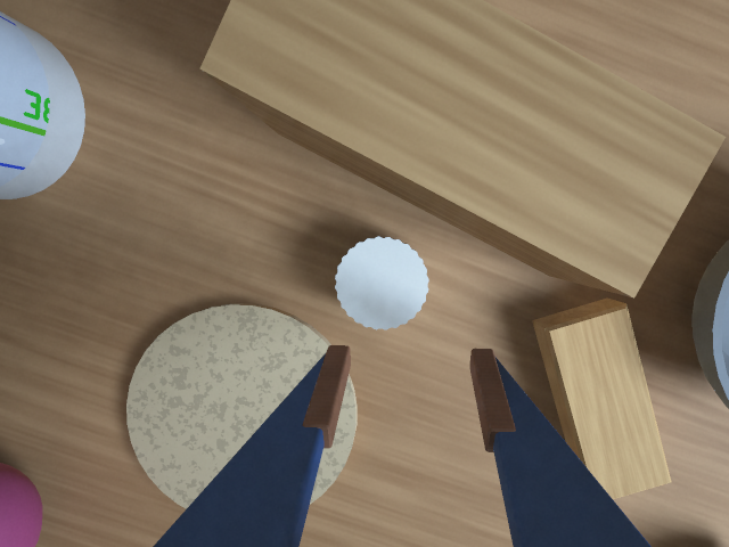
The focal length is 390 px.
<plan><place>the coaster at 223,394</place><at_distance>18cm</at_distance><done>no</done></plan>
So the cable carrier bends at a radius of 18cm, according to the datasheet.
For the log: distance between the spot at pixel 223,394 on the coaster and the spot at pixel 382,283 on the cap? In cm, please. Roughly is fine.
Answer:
8cm
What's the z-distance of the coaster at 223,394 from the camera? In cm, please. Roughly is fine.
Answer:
16cm
